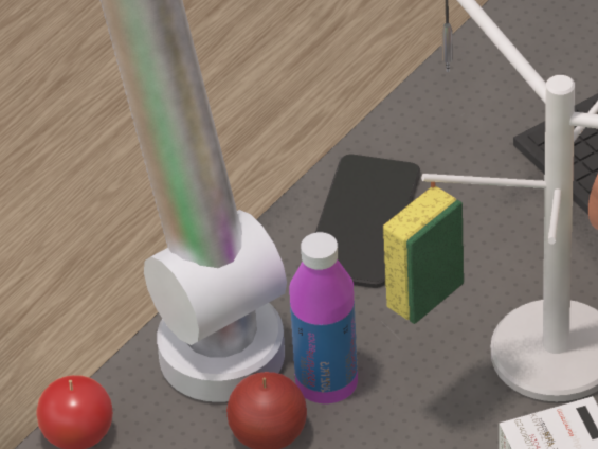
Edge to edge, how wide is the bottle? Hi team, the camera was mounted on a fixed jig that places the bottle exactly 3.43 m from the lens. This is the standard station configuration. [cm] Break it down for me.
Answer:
Depth ≈ 343.0 cm (your figure)
Edges: (291, 320), (353, 316)
Size in the image = sqrt((353 - 291)^2 + (320 - 316)^2) = 62 px
Focal length ≈ 3230 px
True size = depth * size in the image / focal length = 343.0 * 62 / 3230 = 6.6 cm
